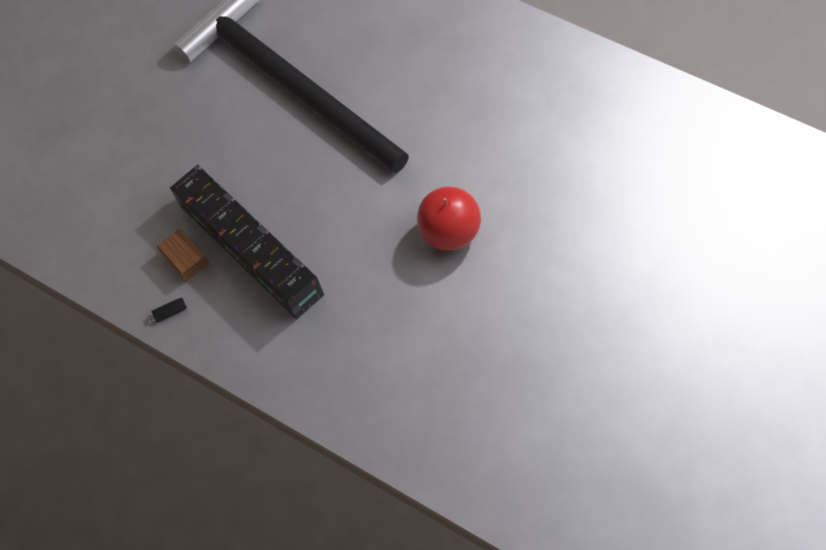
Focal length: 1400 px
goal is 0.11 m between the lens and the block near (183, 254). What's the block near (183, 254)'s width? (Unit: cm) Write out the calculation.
Distance ~ 143.5 cm
Edge pixels: (171, 265), (195, 244)
Size in the image = sqrt((195 - 171)**2 + (265 - 244)**2) = 32 px
Physical size = distance * size in the image / focal length = 143.5 * 32 / 1400 = 3.3 cm
